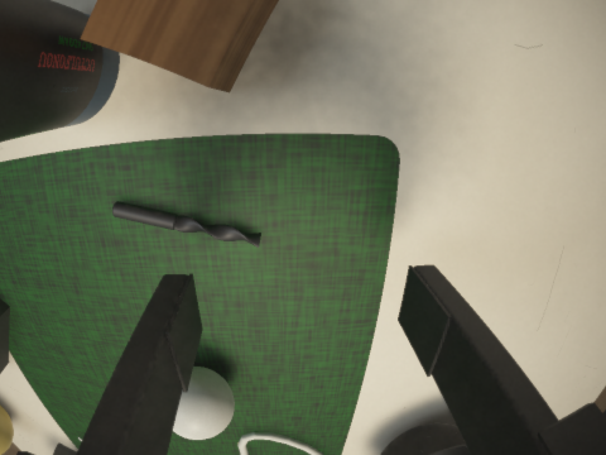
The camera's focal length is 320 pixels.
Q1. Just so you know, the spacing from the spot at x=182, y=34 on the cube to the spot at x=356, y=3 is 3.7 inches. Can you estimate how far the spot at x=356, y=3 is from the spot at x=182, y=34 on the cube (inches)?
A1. 3.7 inches

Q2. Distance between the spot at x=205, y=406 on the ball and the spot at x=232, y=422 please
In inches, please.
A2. 3.7 inches

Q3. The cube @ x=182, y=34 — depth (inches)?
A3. 3.3 inches

